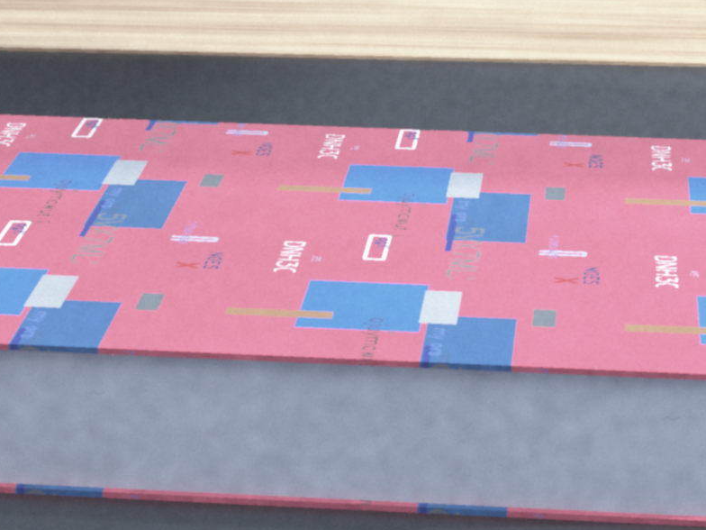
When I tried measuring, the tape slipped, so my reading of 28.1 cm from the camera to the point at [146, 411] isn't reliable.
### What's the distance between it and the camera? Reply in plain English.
Seen from the camera, the point at [146, 411] lies at a depth of 38.6 cm.

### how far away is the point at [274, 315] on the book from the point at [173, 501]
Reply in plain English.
The straight-line distance between the point at [274, 315] on the book and the point at [173, 501] is 3.3 cm.

